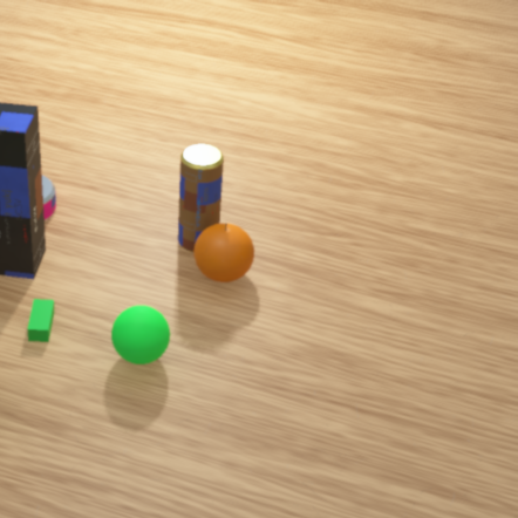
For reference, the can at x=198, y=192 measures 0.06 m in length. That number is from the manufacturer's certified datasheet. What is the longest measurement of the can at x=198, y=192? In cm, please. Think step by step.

Physical size ≈ 6.0 cm (from the question)
There's nothing to calculate: the length is 6.0 cm.
